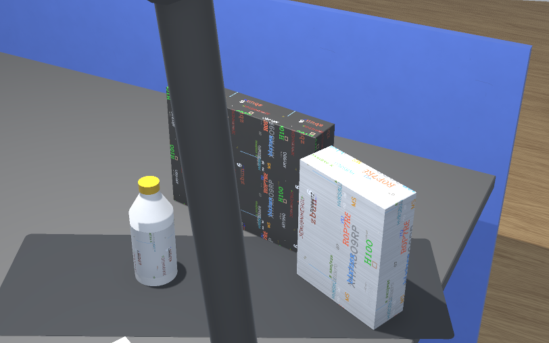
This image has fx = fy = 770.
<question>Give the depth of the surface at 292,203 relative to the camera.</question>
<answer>47.3 in.</answer>
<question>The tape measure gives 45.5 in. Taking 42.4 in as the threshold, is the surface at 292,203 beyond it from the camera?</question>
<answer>Yes.</answer>
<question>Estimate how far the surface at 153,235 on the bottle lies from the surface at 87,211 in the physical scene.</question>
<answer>9.9 in.</answer>
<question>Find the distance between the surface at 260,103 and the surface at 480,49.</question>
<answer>18.1 in.</answer>
